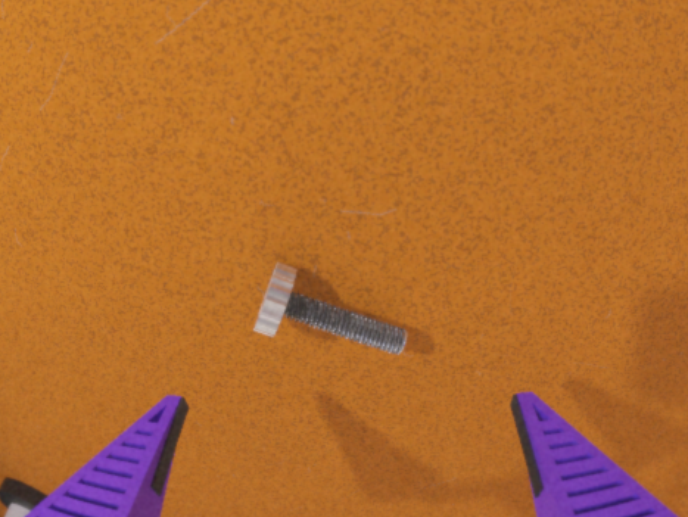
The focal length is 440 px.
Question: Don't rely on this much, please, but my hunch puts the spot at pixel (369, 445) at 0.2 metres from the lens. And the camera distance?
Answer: 0.207 metres

